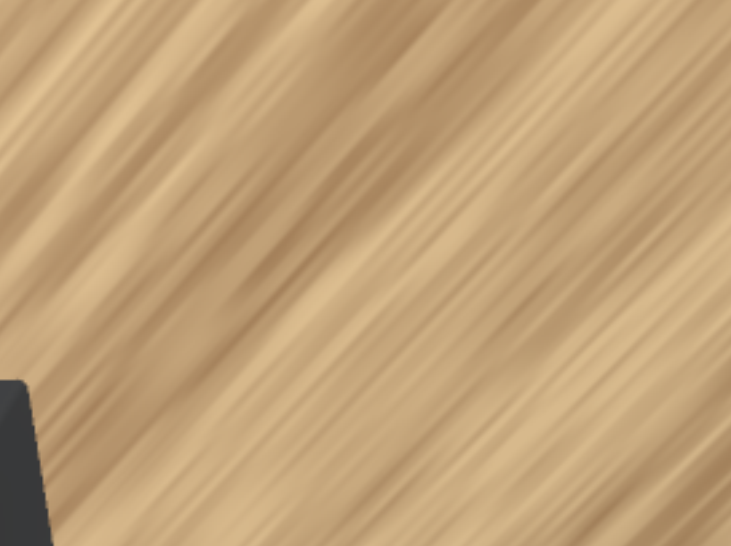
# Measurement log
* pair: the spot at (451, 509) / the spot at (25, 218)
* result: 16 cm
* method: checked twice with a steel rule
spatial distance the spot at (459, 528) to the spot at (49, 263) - 15 cm.
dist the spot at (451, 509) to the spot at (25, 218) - 16 cm.
